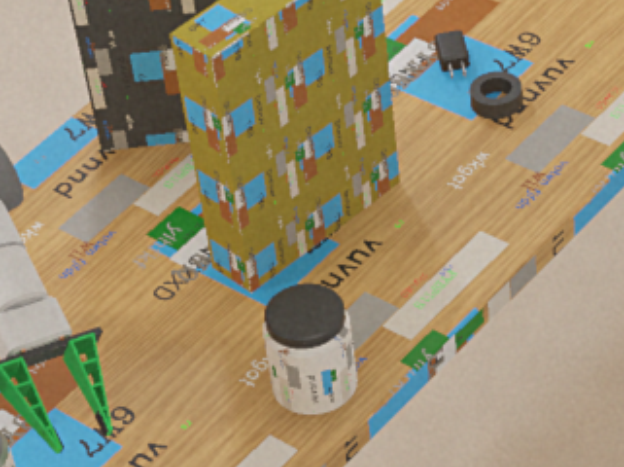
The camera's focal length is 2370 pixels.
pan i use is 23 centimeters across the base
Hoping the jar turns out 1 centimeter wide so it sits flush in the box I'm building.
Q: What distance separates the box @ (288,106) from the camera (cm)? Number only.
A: 216
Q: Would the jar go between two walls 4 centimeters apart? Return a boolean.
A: false
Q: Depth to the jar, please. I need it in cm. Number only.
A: 209
